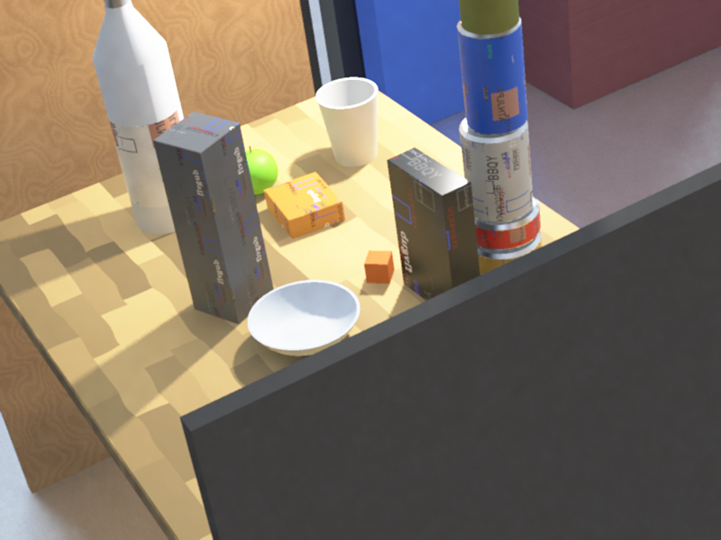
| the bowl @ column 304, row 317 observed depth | 1.57 meters. |
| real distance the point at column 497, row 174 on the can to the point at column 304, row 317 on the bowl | 0.27 meters. |
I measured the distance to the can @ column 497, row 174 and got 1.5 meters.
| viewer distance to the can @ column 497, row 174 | 1.5 meters. |
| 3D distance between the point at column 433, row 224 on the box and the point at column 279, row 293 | 0.2 meters. |
